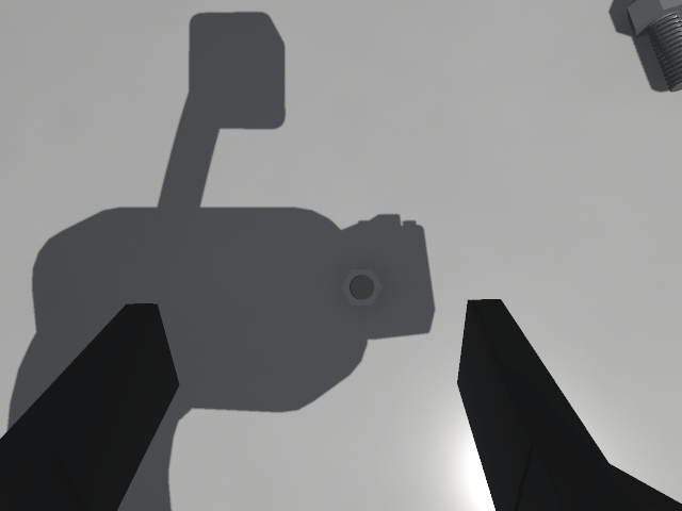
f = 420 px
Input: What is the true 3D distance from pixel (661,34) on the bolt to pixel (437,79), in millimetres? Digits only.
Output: 74
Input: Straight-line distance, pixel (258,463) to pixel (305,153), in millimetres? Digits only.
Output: 117
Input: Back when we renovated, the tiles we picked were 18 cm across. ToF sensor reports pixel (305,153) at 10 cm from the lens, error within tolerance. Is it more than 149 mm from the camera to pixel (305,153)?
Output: Nope
